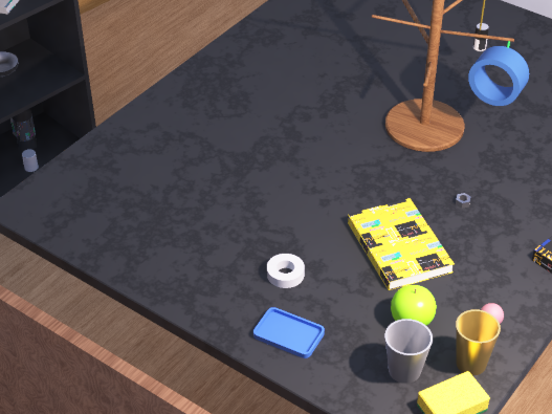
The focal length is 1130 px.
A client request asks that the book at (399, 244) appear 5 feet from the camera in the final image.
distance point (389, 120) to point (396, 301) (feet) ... 2
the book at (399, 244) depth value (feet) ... 7
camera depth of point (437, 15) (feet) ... 7
